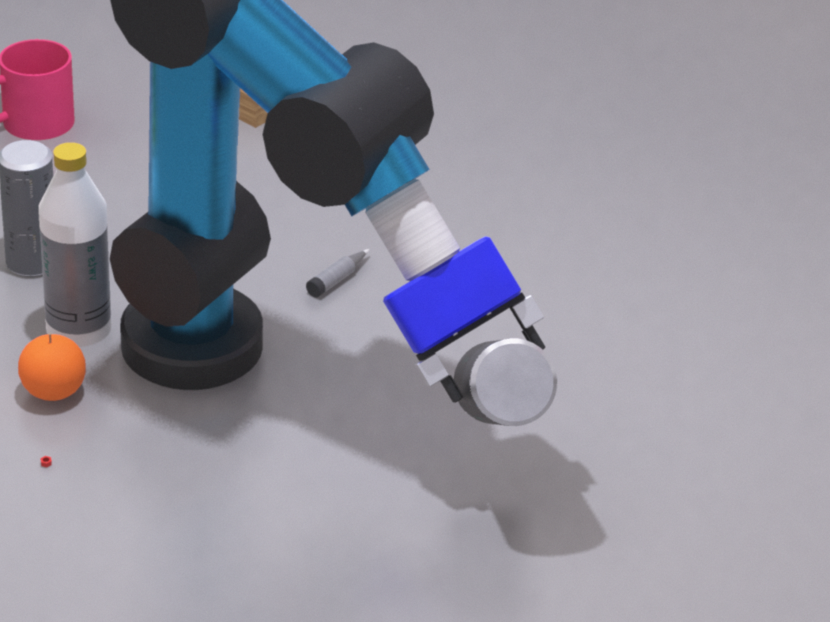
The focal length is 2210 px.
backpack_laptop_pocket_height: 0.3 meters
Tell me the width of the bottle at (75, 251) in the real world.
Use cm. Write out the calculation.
Depth ≈ 207.7 cm
Edge pixels: (41, 246), (107, 243)
Size in pixels = √((107 − 41)² + (246 − 243)²) = 66 px
True size = depth × size in pixels ÷ focal length = 207.7 × 66 ÷ 2210 = 6.2 cm
